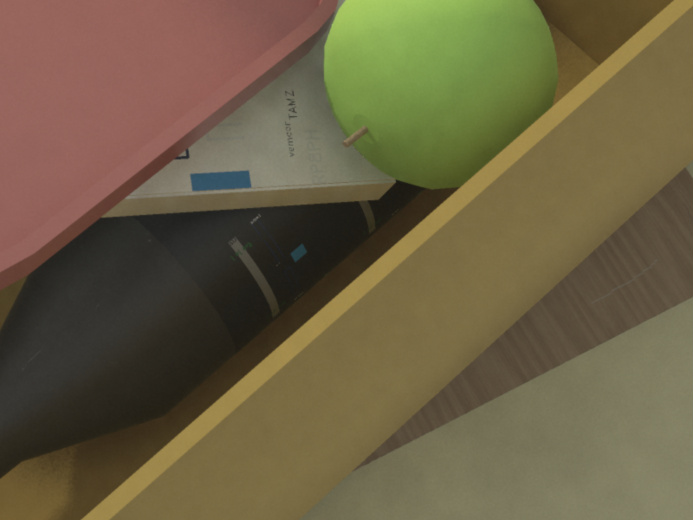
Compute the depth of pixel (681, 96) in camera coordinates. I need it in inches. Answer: 26
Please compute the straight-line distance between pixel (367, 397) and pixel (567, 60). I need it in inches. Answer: 8
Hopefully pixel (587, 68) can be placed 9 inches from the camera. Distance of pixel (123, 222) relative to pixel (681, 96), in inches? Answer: 8
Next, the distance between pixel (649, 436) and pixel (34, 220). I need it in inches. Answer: 11
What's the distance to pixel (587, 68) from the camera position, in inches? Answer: 31
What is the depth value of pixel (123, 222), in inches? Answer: 27
